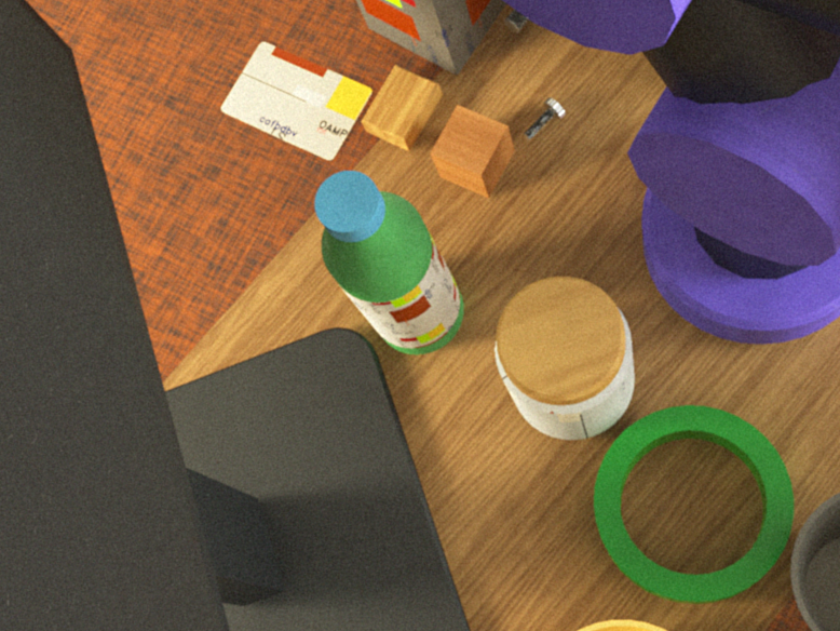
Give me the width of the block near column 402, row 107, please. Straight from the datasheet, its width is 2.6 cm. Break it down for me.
True size ≈ 2.6 cm, as given
So the width is 2.6 cm.
